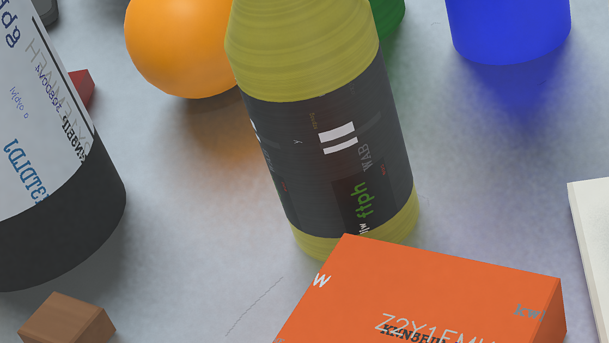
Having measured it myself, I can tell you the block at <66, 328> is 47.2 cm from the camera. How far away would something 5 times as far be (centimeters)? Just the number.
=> 236
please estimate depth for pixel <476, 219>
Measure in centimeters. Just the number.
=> 48.4
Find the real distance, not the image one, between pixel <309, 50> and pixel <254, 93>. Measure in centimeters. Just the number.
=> 3.7
